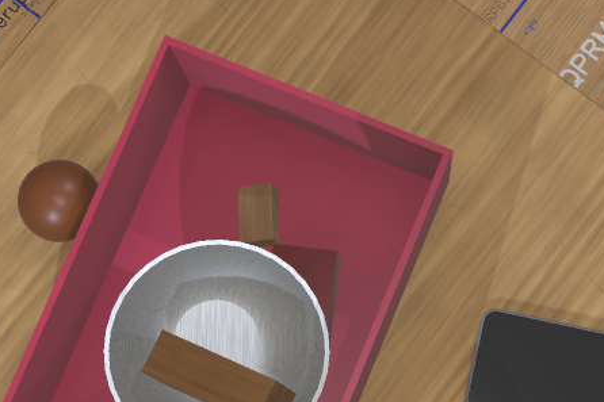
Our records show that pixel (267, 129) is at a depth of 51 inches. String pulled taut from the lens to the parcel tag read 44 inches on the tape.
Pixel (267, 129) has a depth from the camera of 51 inches.
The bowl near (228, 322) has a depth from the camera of 48 inches.
